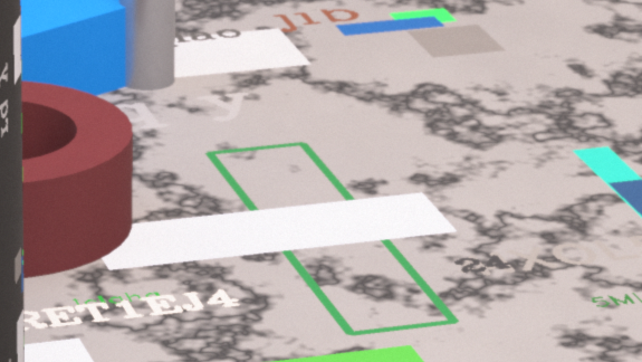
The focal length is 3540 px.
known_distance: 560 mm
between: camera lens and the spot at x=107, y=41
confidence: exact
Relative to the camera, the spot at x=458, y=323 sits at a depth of 485 mm.
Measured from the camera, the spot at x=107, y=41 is 560 mm away.
